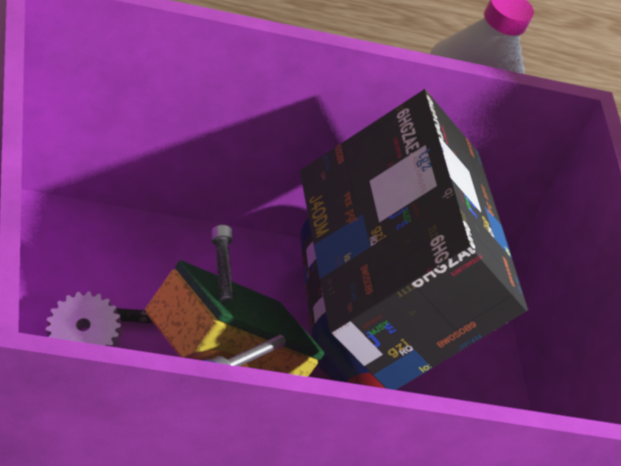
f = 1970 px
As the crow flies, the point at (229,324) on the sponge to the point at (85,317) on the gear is 3.9 inches.
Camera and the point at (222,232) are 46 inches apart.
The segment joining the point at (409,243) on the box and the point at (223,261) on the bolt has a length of 4.6 inches.
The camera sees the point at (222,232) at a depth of 46 inches.
